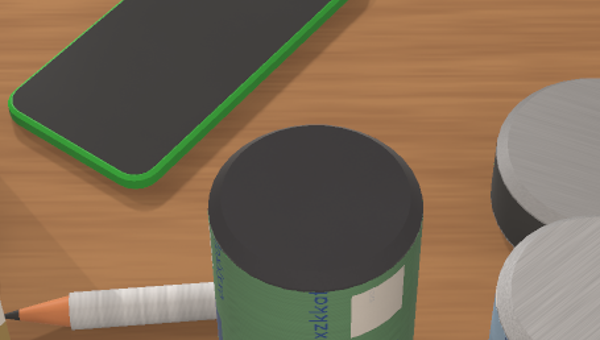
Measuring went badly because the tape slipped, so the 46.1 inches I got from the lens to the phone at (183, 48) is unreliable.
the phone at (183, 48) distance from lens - 27 inches.
